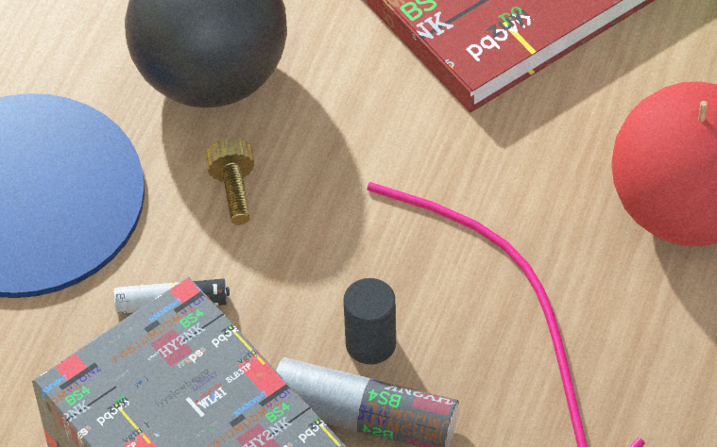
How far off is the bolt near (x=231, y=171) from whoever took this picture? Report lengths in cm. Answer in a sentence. Its depth is about 107.1 centimetres.
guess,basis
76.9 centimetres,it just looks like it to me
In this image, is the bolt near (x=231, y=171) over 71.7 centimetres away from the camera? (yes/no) yes
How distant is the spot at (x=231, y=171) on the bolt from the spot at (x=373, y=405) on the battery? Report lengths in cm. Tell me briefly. Estimated: 12.8 centimetres.
